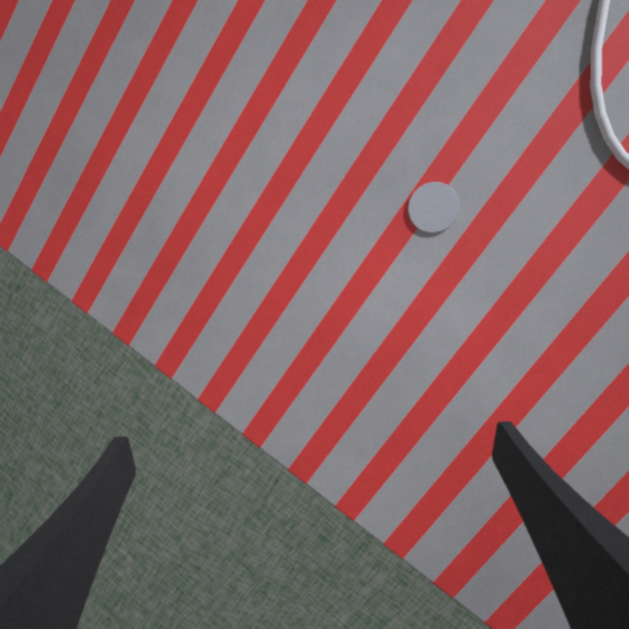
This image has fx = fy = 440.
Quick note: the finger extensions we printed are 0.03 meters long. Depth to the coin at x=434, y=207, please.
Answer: Around 0.19 meters
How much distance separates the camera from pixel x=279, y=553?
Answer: Around 1.12 meters
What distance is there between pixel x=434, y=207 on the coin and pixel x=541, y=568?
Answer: Around 0.17 meters
